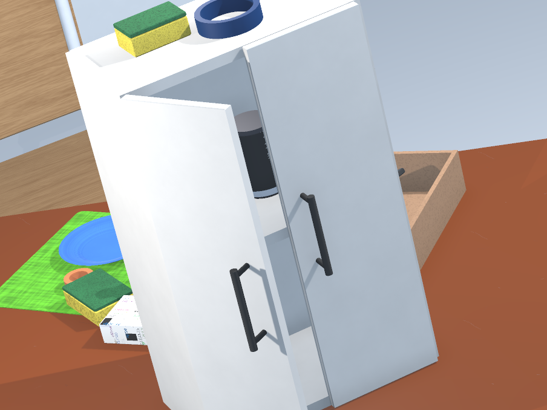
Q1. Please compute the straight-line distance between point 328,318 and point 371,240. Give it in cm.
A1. 13 cm

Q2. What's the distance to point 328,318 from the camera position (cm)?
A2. 384 cm

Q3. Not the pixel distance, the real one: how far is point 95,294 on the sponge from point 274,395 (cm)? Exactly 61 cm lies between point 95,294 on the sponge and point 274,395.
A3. 61 cm

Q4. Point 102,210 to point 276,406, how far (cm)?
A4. 92 cm

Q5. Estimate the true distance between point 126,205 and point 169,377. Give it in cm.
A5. 28 cm

